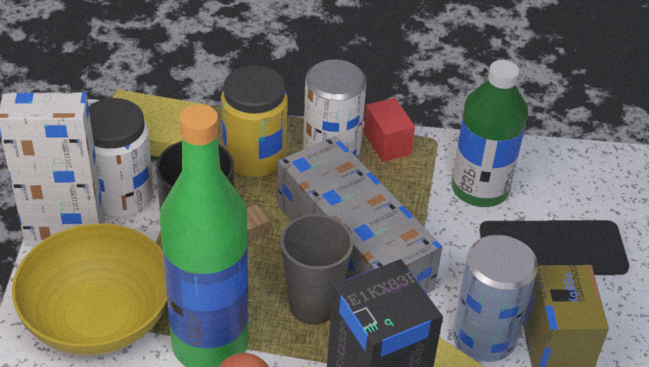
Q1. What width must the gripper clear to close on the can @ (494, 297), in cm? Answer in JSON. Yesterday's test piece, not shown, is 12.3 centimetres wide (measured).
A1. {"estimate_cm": 6.4}

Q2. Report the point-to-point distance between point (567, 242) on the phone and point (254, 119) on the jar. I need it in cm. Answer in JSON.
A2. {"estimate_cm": 36.2}

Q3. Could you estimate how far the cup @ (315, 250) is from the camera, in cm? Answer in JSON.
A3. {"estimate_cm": 113.7}

